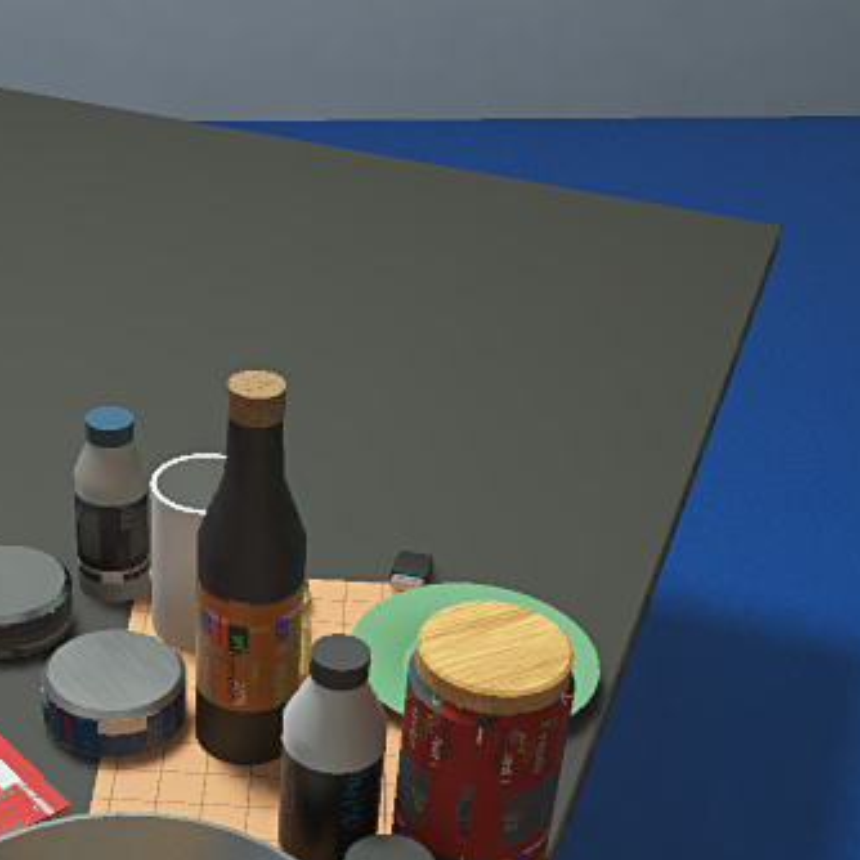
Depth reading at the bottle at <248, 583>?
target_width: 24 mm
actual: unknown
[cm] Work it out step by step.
Physical size ≈ 5.8 cm
Opposite edges: (196, 567), (305, 567)
Size in the image = 305 - 196 = 109 px
Focal length ≈ 1630 px
Distance = focal length × physical size / size in the image = 1630 × 5.8 / 109 = 86.7 cm
